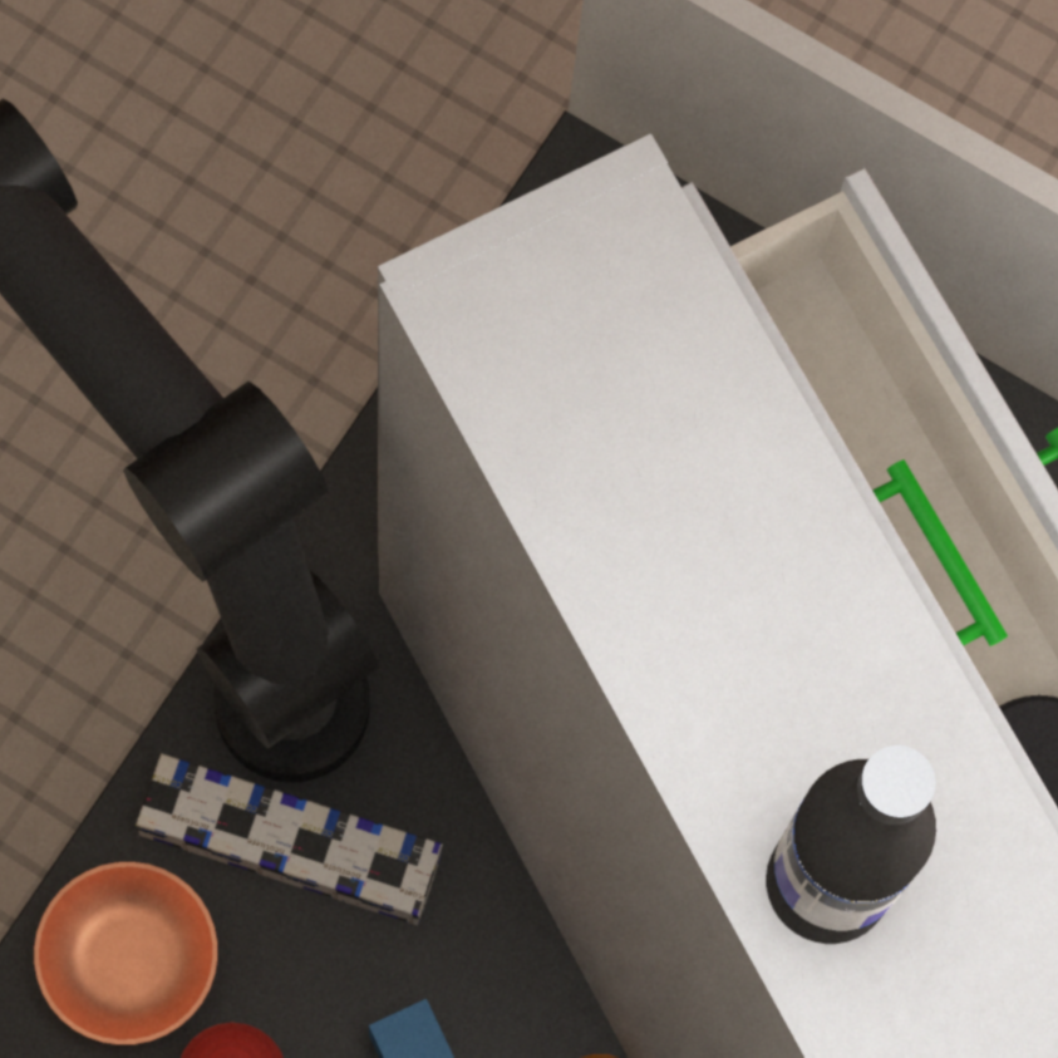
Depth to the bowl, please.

223 centimetres.

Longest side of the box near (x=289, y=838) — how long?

19 centimetres.

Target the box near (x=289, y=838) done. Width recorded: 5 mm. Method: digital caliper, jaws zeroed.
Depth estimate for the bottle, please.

147 centimetres.

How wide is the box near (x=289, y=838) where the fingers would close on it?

5 mm can't be right. It looks like about 5 centimetres.

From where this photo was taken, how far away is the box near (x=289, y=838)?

221 centimetres.

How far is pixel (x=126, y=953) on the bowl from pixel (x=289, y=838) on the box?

13 centimetres.

